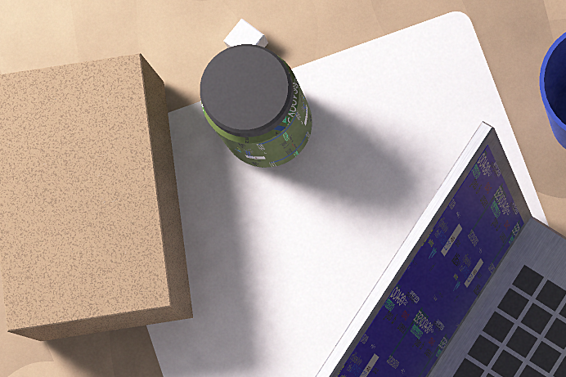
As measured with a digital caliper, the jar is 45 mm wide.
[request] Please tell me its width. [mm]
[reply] 45 millimeters
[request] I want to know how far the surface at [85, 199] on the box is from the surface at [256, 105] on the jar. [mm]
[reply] ~95 millimeters
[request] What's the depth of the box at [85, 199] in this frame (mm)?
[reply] ~720 millimeters
